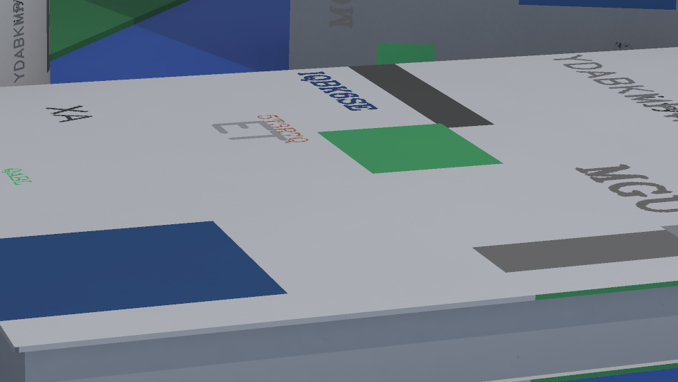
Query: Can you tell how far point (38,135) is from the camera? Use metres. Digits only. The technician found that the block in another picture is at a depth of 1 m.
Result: 0.477
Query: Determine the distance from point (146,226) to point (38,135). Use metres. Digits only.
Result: 0.068
